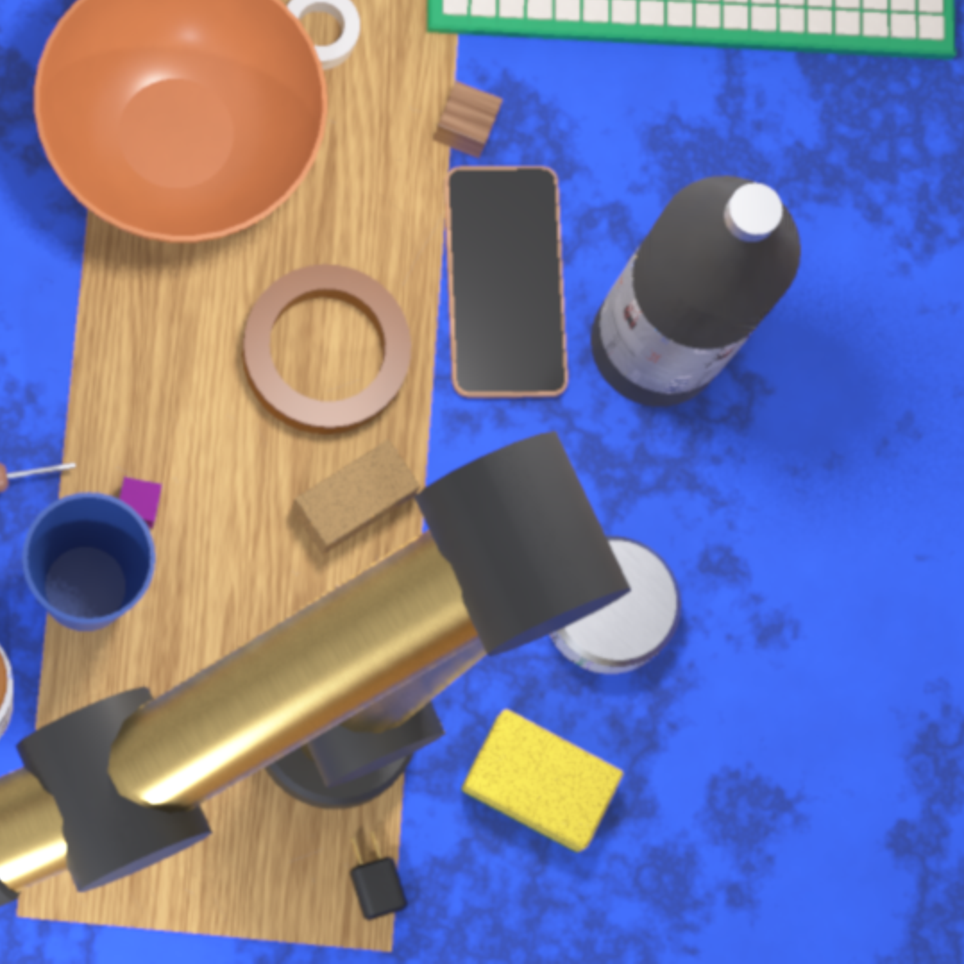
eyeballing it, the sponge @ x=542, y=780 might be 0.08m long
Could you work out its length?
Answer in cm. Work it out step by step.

Distance: about 213.3 cm
Opposite edges: (481, 749), (601, 813)
Size in the image = sqrt((601 - 481)^2 + (813 - 749)^2) = 136 px
Focal length: about 3390 px
Actual size = distance * size in the image / focal length = 213.3 * 136 / 3390 = 8.6 cm
